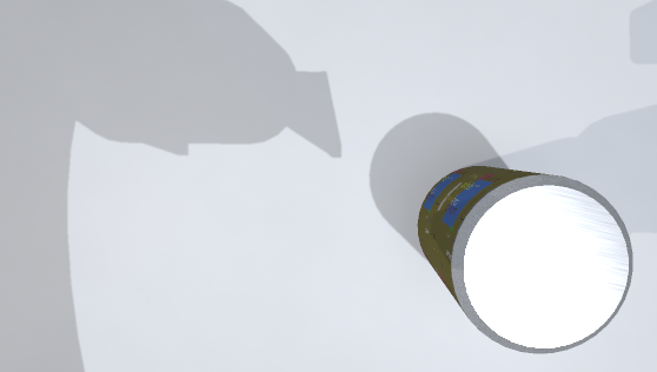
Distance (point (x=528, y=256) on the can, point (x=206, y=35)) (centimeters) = 22
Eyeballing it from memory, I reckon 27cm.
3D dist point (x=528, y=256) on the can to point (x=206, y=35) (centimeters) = 22
